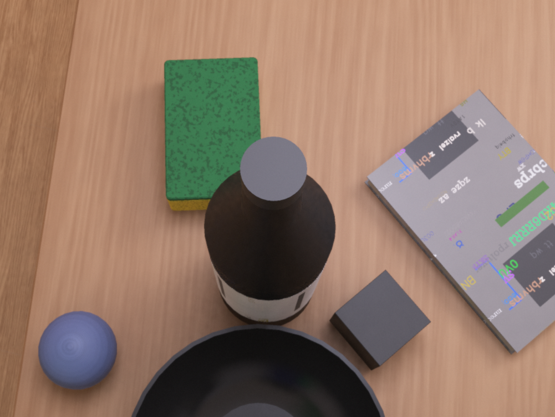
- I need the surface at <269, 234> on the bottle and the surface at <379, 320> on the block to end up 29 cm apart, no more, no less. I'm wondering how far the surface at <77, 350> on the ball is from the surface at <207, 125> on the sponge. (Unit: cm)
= 19.5
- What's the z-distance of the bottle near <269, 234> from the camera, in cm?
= 44.3
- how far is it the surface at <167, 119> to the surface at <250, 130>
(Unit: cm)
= 6.5
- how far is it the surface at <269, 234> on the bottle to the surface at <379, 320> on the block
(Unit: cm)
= 20.6
